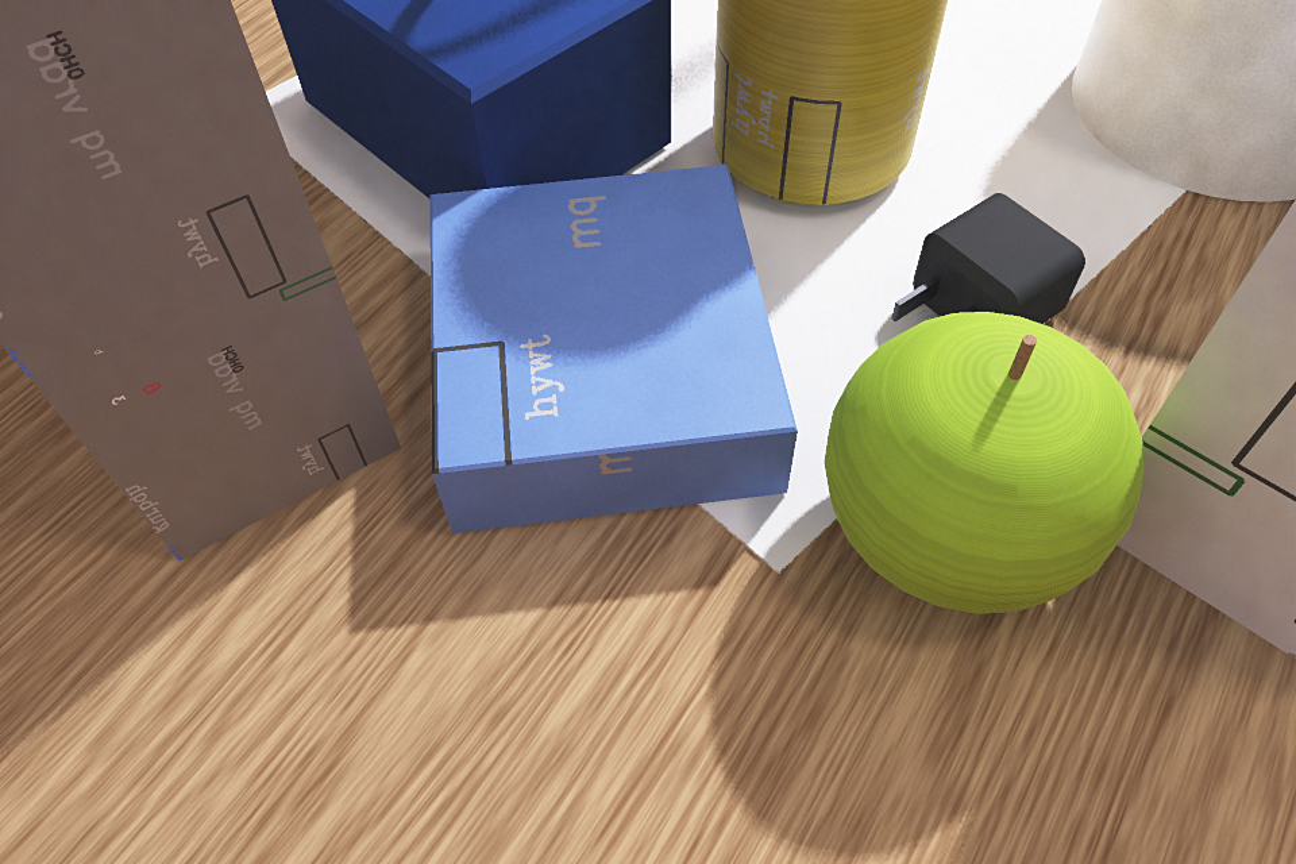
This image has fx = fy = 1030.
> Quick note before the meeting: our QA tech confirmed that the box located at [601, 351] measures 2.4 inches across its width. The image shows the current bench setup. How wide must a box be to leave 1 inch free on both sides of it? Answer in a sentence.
It works out to 4.4 inches.
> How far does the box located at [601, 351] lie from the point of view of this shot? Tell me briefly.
7.2 inches.
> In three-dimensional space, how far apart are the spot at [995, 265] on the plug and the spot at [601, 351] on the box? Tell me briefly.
3.1 inches
